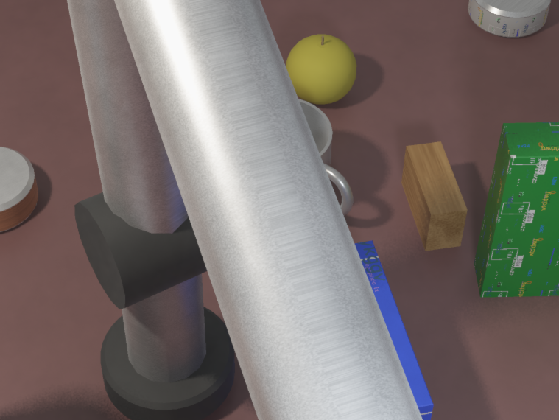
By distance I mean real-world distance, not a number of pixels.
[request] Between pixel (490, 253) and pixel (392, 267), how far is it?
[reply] 10.3 centimeters
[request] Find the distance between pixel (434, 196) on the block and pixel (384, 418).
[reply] 62.5 centimeters
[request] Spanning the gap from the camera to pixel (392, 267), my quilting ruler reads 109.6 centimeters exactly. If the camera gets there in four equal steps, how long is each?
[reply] 27.4 centimeters
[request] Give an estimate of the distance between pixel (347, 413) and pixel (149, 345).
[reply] 47.9 centimeters
